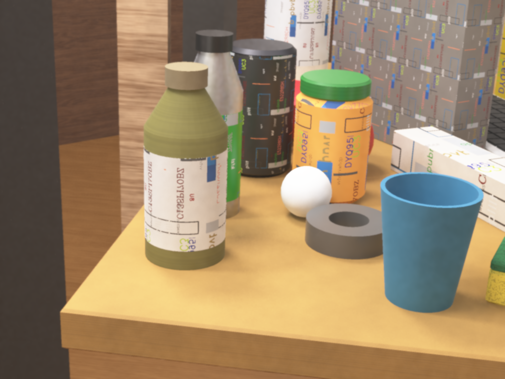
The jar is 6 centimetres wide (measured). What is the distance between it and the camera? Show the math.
Physical size ≈ 6.0 cm, as given
Endpoints: (294, 134), (369, 138)
Apparent size = √((369 − 294)² + (138 − 134)²) = 75 px
Focal length ≈ 830 px
Depth = focal length × physical size / apparent size = 830 × 6.0 / 75 = 66.4 cm
